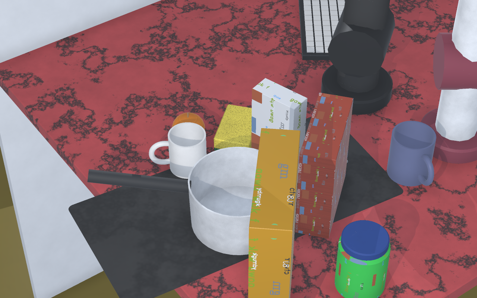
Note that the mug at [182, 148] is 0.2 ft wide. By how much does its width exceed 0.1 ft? 0.1 ft
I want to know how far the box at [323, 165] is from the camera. approximately 4.5 ft
